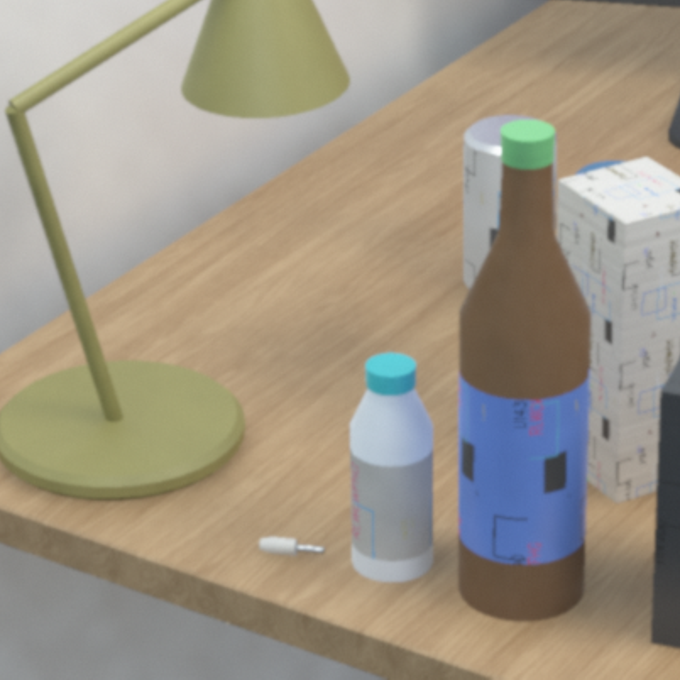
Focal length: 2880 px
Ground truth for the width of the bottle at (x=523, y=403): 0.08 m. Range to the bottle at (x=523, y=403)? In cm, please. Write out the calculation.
Physical size ≈ 8.0 cm, as given
Edges: (459, 371), (589, 371)
Size in pixels = 589 − 459 = 130 px
Depth = focal length × physical size ÷ size in pixels = 2880 × 8.0 ÷ 130 = 177.2 cm
